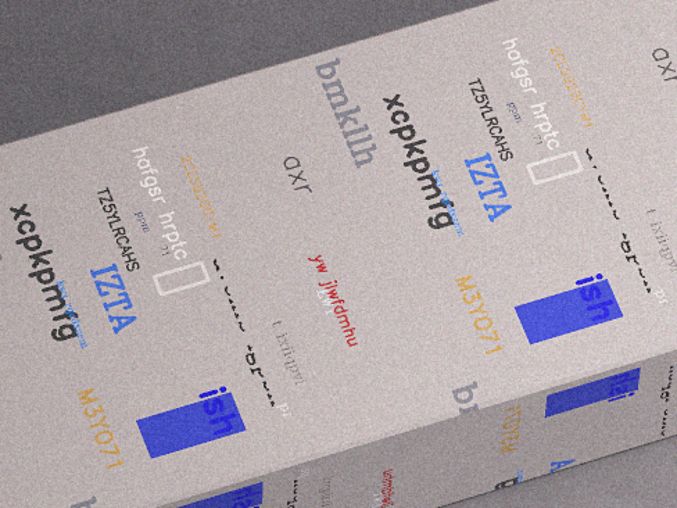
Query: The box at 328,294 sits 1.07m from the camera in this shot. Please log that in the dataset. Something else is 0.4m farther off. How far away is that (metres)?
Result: 1.47m
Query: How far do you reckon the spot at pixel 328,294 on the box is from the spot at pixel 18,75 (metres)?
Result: 0.08m
